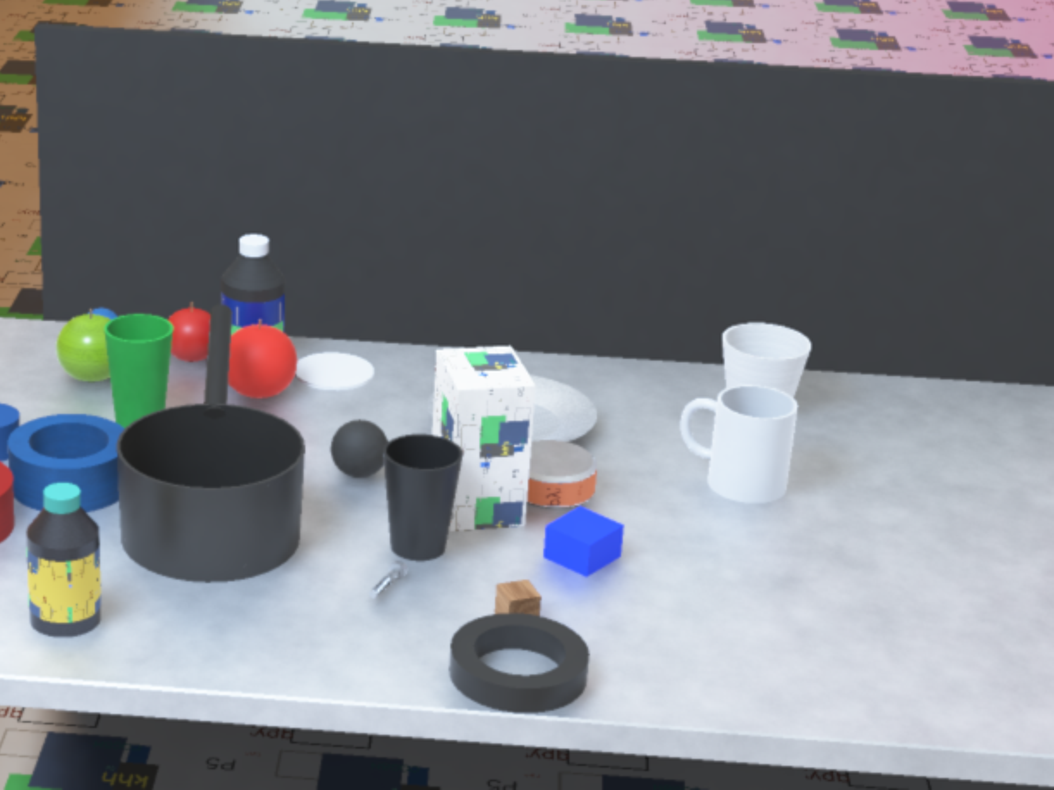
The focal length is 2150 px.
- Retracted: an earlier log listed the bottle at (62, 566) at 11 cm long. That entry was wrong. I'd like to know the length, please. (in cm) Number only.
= 13
